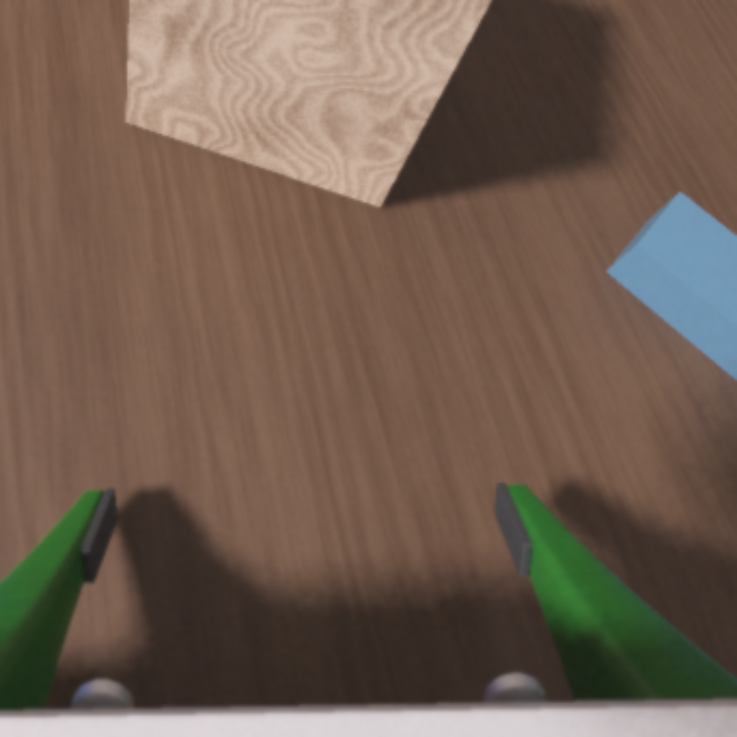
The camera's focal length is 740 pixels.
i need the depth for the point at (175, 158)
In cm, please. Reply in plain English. The depth is 15 cm.
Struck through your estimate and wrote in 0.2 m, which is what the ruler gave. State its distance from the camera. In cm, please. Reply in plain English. That's 20 cm.
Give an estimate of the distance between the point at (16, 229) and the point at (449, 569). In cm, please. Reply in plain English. Straight line: 13.4 cm.
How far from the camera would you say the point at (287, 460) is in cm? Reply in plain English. It's 17.6 cm away.
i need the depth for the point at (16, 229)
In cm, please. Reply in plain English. That's 17.7 cm.
